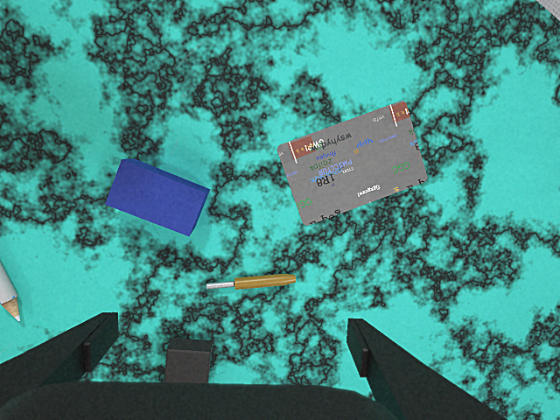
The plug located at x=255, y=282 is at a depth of 237 mm.
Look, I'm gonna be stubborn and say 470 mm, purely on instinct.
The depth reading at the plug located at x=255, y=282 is 237 mm.
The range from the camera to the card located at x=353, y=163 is 238 mm.
